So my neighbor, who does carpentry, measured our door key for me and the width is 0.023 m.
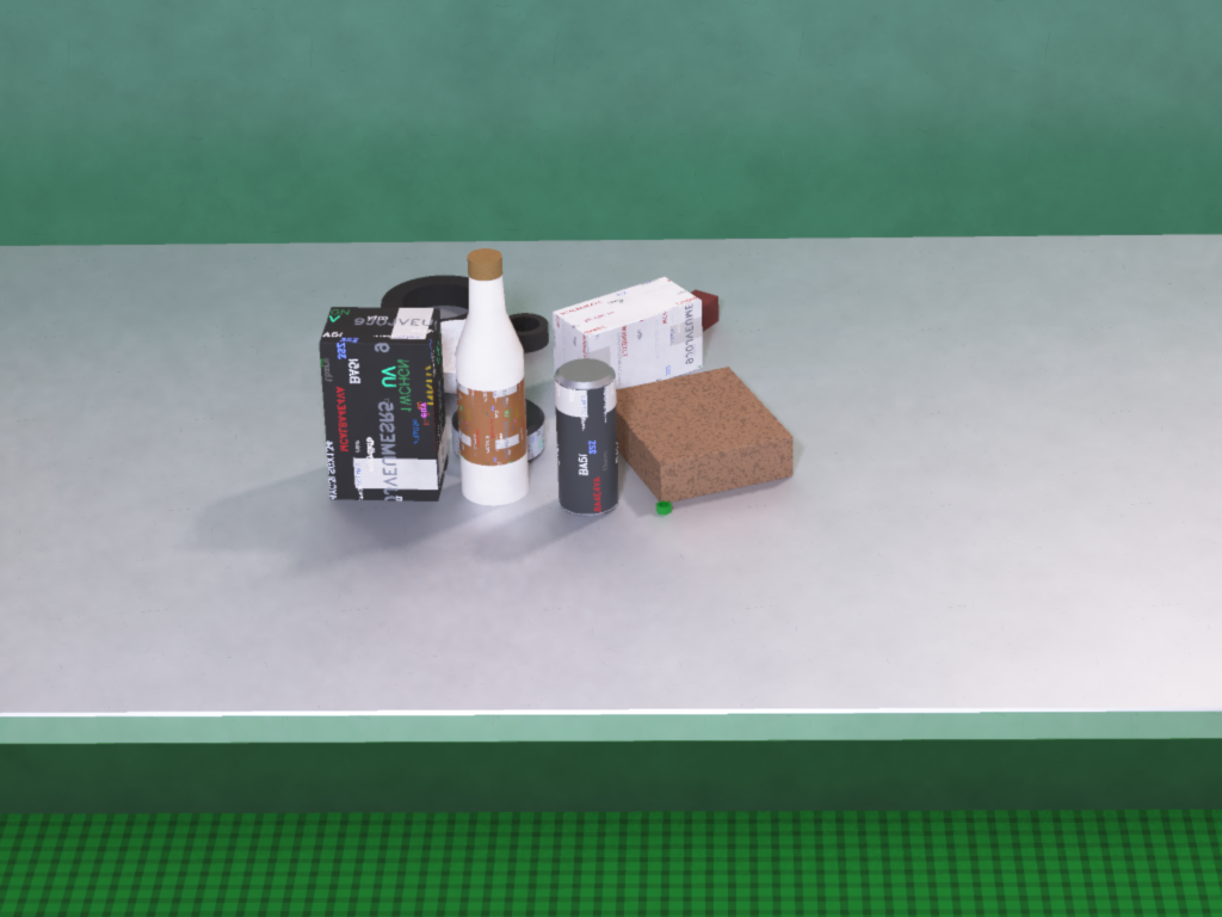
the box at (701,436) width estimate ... 0.14 m
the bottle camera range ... 2.99 m
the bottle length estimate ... 0.24 m
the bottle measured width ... 0.06 m
